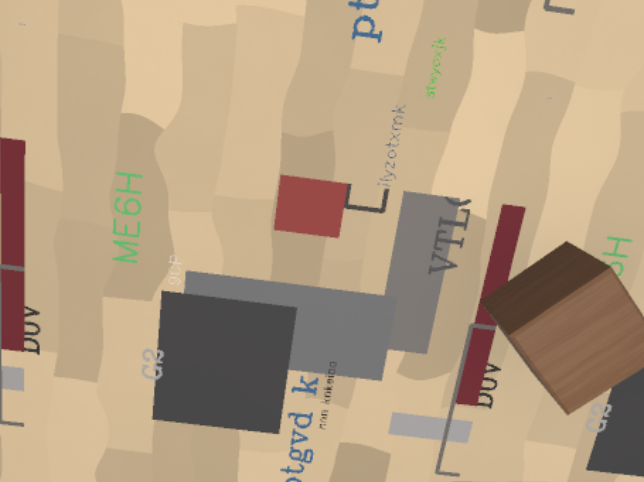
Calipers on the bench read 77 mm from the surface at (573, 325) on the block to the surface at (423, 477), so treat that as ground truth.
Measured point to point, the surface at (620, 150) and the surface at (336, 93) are 82 mm apart.
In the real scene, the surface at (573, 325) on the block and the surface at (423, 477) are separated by 77 mm, point to point.
